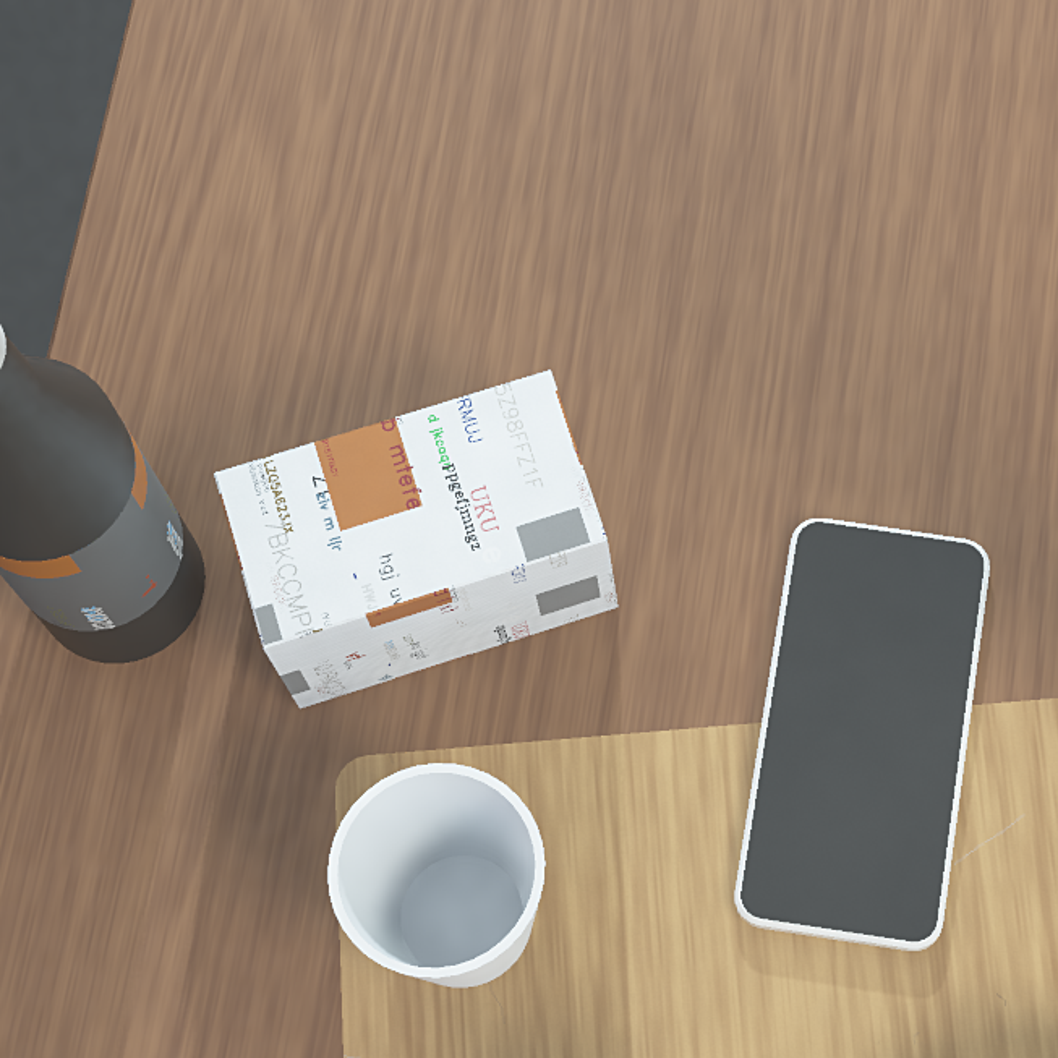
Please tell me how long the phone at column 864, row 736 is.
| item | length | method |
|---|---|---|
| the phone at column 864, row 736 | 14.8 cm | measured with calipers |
14.8 cm.
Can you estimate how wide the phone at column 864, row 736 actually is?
7.1 cm.
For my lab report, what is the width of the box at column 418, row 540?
11.7 cm.
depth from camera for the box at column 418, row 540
88.2 cm.
